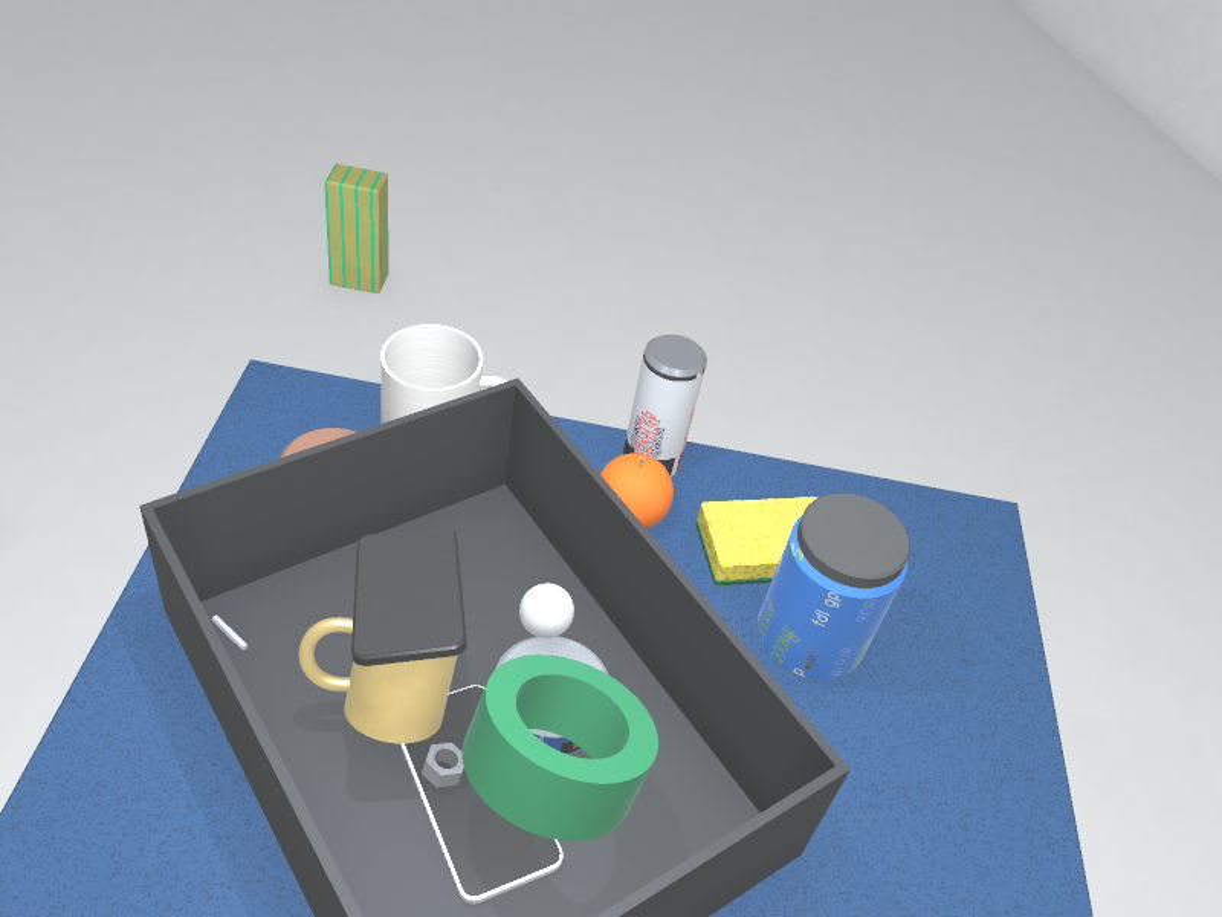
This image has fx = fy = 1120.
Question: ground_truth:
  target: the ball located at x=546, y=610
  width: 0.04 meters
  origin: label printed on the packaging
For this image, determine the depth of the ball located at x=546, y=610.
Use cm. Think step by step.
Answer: Actual size = 4.0 cm (as stated)
Opposite edges: (520, 611), (573, 611)
Size in pixels = 573 − 520 = 53 px
Distance = focal length × actual size / size in pixels = 1120 × 4.0 / 53 = 84.5 cm
